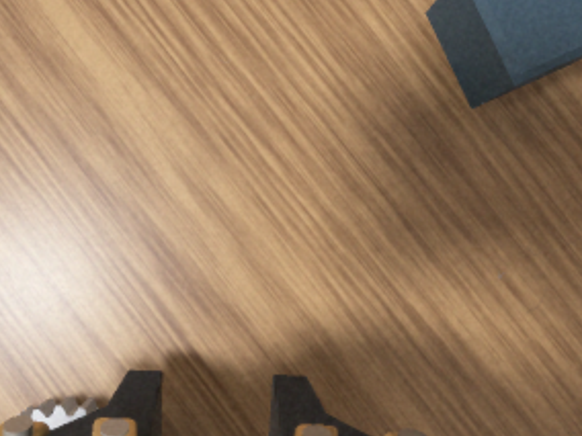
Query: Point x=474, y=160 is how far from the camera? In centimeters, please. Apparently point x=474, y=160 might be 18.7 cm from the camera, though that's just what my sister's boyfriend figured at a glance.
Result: Approximately 13.5 cm
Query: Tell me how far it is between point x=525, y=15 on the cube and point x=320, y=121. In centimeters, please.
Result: Approximately 4.4 cm
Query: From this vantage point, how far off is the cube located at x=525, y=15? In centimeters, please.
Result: Approximately 11.2 cm
